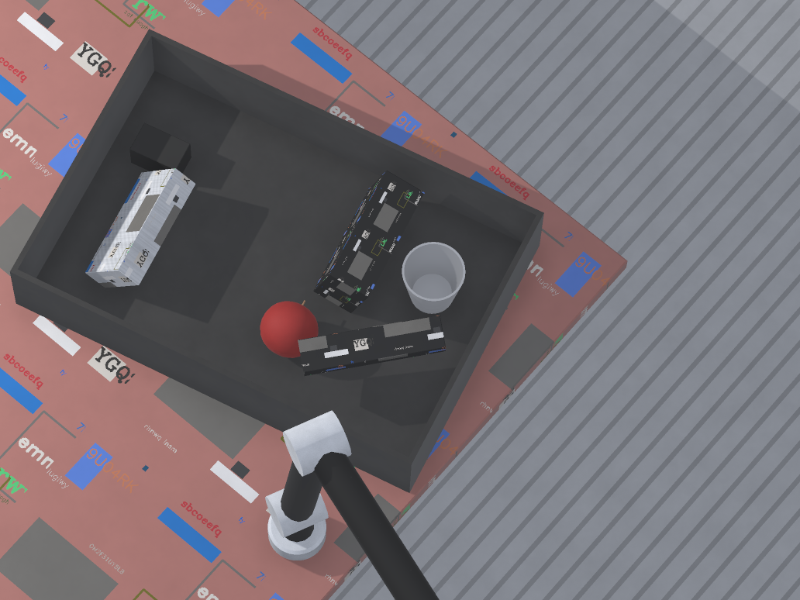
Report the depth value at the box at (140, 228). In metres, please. It's roughly 5.48 m from the lens.
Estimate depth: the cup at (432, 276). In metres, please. Around 5.55 m.
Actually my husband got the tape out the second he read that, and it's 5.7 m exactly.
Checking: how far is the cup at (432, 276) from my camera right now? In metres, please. According to the information above, 5.7 m.
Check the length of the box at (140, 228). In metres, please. 0.19 m end to end.
